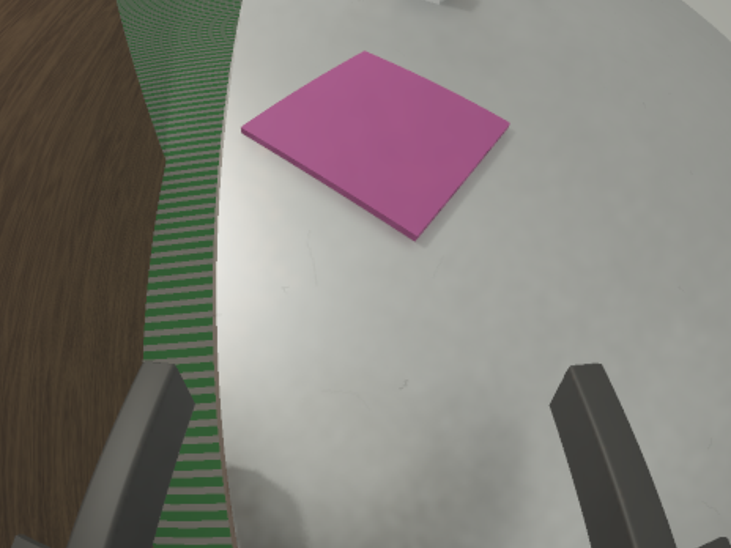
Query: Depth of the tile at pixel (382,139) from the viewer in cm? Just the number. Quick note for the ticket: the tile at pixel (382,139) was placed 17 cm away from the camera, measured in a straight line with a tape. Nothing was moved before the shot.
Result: 17
